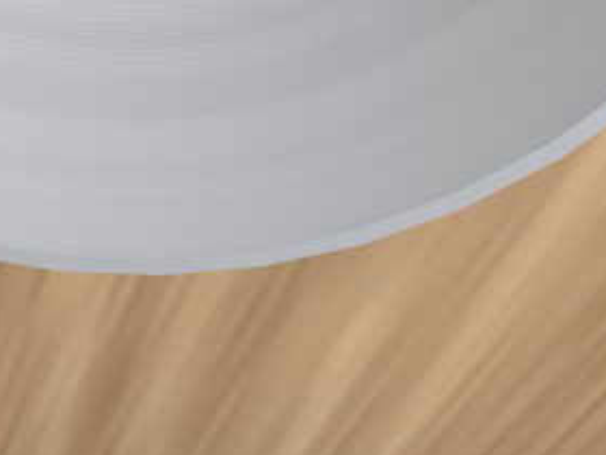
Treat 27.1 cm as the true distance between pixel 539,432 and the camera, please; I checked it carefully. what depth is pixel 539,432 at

27.1 cm

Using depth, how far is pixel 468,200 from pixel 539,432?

About 11.2 cm

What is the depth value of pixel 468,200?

About 17.8 cm

